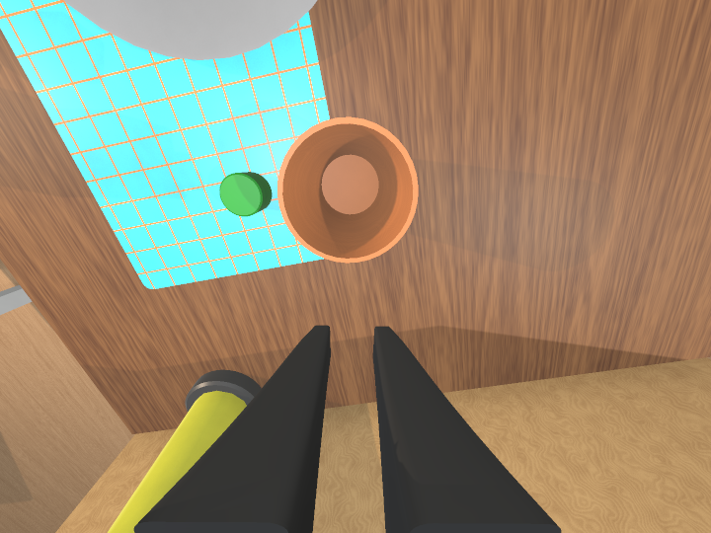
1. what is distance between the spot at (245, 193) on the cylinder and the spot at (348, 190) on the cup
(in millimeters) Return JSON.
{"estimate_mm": 85}
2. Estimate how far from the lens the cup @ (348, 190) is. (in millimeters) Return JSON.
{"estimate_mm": 226}
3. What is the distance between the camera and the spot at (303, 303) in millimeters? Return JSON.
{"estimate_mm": 274}
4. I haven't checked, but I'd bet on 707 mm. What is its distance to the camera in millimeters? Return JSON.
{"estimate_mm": 274}
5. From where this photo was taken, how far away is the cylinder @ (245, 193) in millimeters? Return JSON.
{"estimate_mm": 204}
